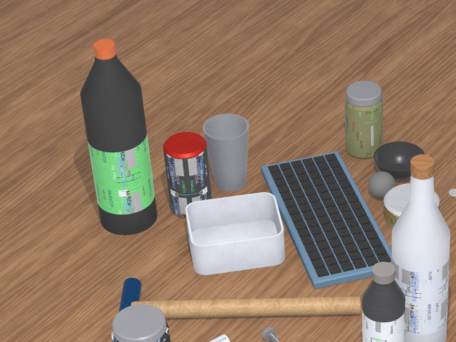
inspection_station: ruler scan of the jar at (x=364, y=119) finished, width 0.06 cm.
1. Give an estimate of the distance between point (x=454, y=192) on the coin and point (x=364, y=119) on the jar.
0.18 metres.
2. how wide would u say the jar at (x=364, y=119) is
That 0.06 cm doesn't fit this picture. I'd estimate 0.06 metres.
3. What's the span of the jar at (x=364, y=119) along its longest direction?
0.13 metres.
